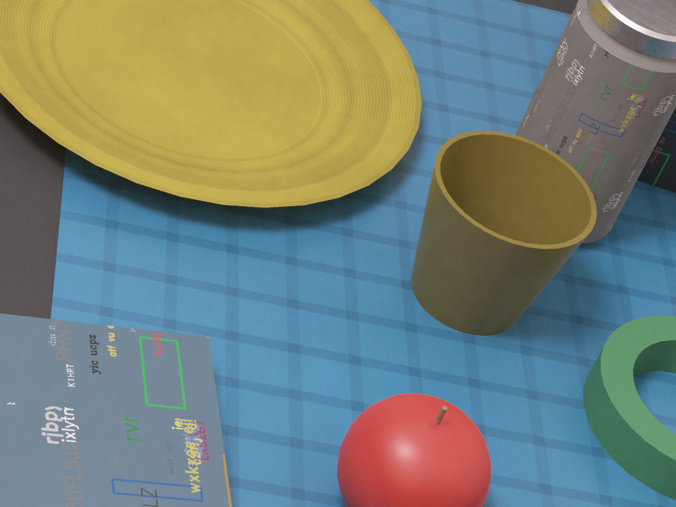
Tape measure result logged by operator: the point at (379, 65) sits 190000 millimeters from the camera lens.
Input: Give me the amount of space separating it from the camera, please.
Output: Roughly 1237 millimeters. The 190000 millimeters figure must have the wrong number or unit.
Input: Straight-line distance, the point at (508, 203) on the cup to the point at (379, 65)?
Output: 145 millimeters.
